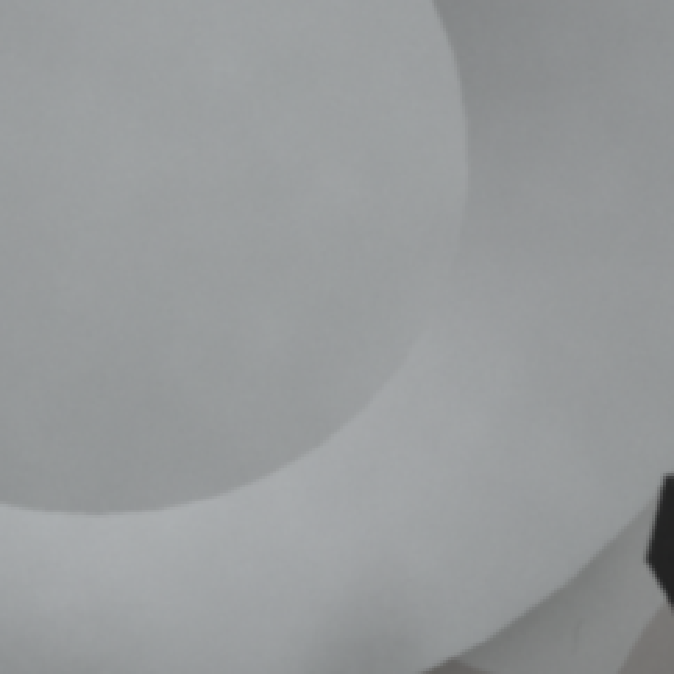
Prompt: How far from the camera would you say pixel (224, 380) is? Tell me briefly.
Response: Its depth is about 18 cm.

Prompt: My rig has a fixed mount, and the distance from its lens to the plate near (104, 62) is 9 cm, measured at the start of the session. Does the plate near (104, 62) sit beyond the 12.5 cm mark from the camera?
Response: nope

